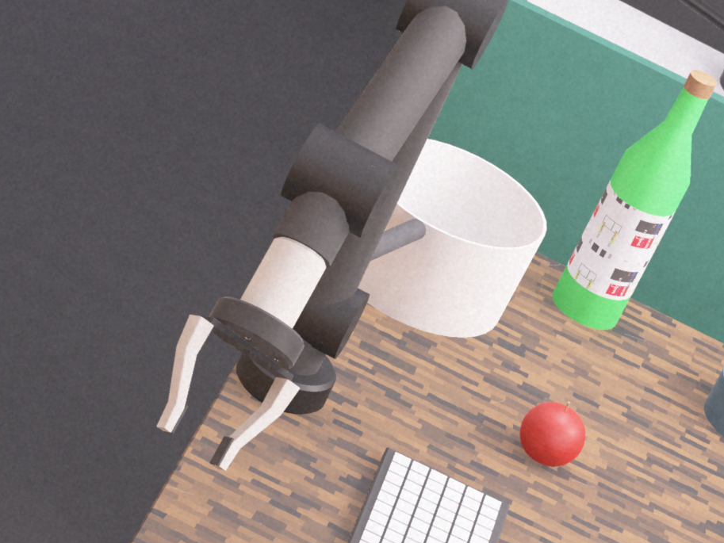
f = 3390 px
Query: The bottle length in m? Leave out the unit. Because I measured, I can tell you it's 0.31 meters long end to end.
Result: 0.31
